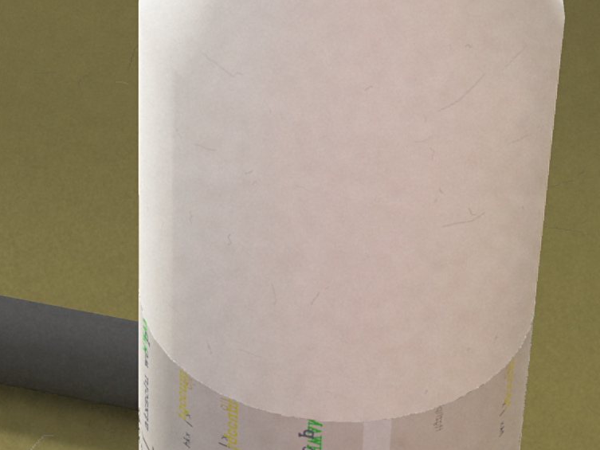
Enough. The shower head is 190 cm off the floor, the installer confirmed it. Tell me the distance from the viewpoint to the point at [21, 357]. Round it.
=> 87 cm
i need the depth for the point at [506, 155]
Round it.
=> 62 cm
